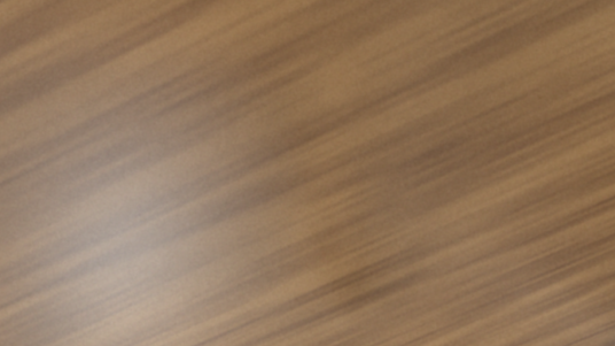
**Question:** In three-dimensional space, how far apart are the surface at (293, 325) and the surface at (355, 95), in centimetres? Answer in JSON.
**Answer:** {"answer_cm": 4.6}

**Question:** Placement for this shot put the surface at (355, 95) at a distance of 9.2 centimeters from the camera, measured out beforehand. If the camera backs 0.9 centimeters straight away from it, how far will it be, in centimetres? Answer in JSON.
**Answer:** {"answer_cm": 10.1}

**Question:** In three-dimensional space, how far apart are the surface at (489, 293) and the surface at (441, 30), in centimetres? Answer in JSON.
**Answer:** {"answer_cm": 5.5}

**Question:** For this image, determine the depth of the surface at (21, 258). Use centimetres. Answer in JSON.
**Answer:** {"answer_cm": 9.9}

